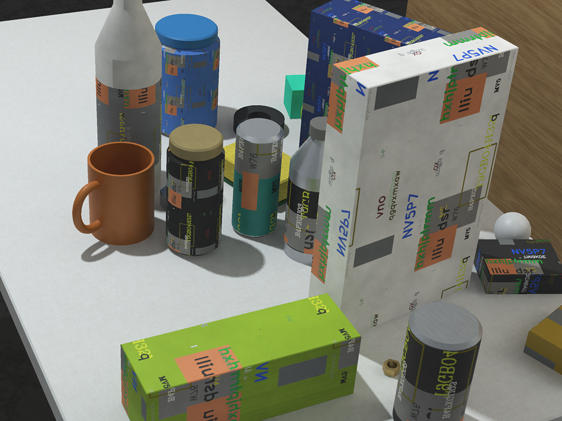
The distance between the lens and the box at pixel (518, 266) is 119 cm.
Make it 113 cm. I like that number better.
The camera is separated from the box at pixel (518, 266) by 119 cm.
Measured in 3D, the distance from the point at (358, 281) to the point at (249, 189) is 20 cm.
